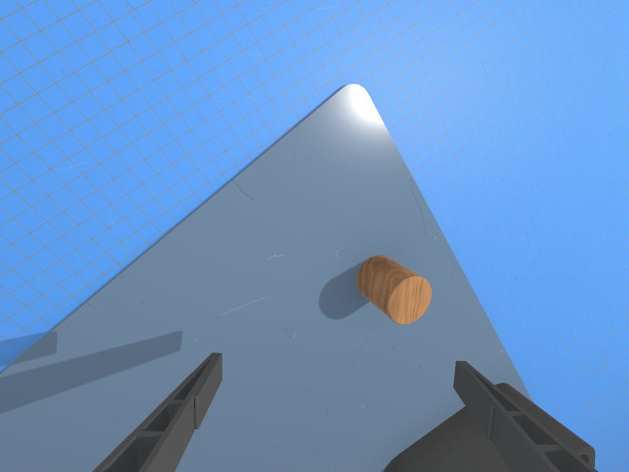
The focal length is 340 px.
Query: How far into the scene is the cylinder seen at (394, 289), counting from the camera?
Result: 0.2m.
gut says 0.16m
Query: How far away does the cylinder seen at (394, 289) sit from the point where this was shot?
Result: 0.2m.
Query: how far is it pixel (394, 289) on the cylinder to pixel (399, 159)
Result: 0.08m.
